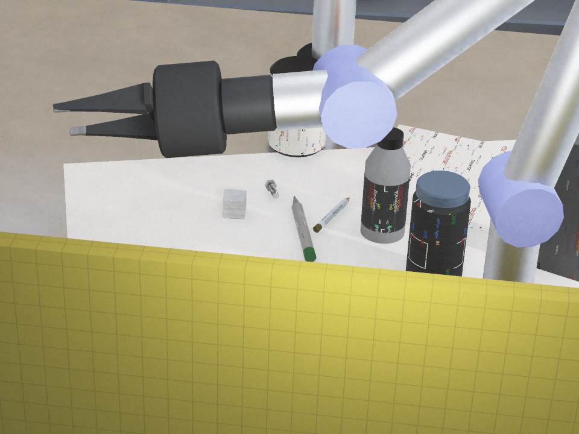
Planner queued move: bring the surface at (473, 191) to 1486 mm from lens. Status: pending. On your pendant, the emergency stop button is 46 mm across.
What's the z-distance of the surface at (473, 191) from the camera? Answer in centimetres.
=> 170.4
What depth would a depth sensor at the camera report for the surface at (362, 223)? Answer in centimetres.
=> 160.5
